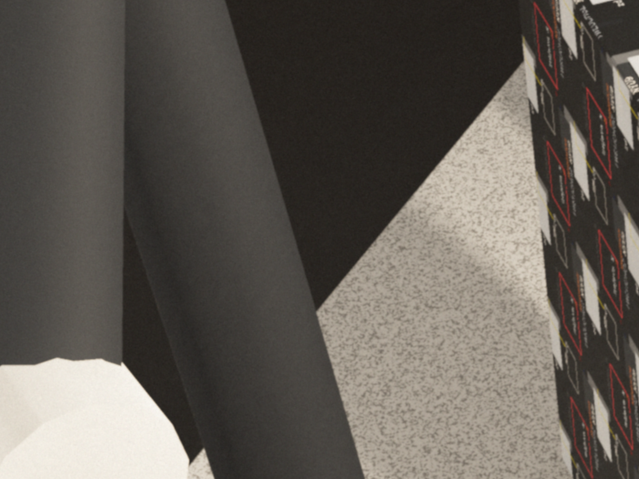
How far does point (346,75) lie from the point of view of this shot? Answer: 306.7 cm
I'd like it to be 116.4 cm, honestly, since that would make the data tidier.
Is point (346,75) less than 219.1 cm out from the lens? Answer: no
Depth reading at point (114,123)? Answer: 108 cm
